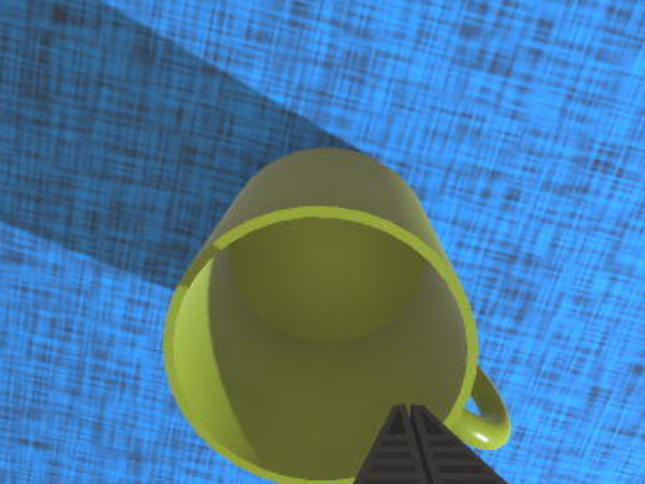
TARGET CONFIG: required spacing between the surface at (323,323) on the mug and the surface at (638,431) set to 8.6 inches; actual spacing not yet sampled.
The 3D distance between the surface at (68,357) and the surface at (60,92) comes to 4.8 inches.
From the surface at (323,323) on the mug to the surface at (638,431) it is 6.2 inches.
